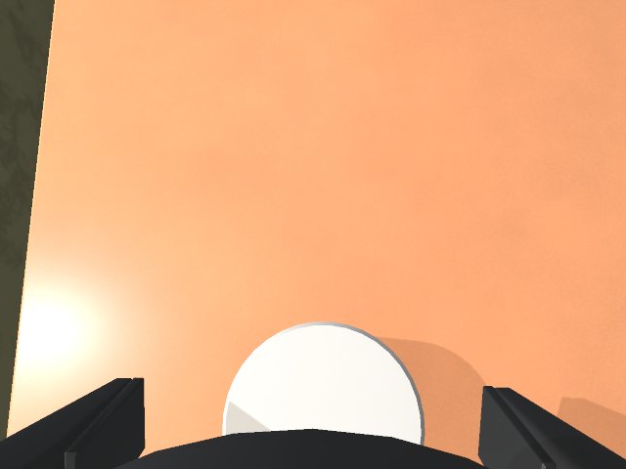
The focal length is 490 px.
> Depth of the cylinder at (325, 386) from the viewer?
0.12 m
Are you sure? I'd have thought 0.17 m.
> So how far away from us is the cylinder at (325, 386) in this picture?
0.12 m
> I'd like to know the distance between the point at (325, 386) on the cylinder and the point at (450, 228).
0.07 m
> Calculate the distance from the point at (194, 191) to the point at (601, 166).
0.15 m
